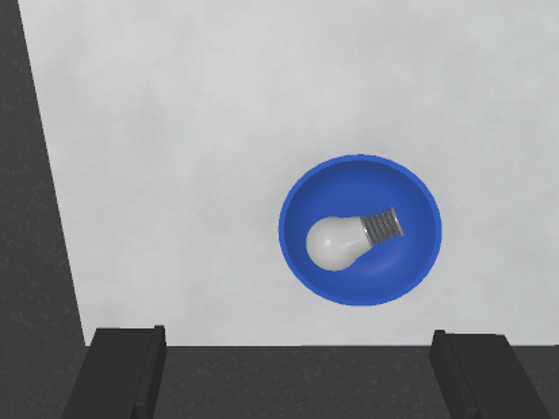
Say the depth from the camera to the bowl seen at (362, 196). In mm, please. 276 millimeters.
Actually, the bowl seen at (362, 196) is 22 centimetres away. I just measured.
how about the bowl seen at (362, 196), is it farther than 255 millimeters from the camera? No.
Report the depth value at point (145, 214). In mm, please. 238 millimeters.
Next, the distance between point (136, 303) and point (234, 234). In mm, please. 64 millimeters.
